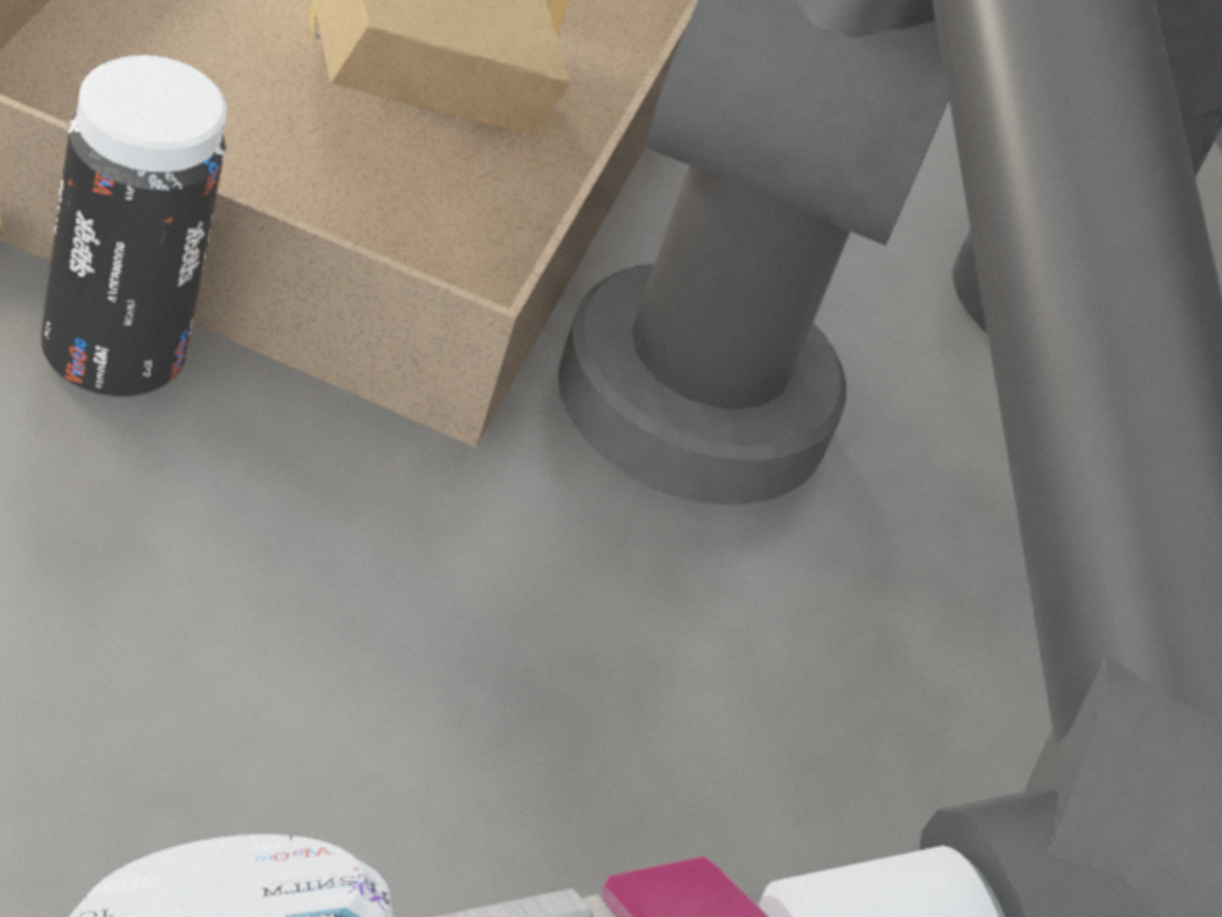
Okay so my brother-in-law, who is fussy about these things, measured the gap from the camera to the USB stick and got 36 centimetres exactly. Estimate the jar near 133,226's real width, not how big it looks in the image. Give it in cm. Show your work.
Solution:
Distance ≈ 97.2 cm
Edges: (58, 214), (208, 239)
Size in pixels = √((208 - 58)² + (239 - 214)²) = 152 px
Focal length ≈ 2450 px
Actual size = distance × size in pixels / focal length = 97.2 × 152 / 2450 = 6.0 cm
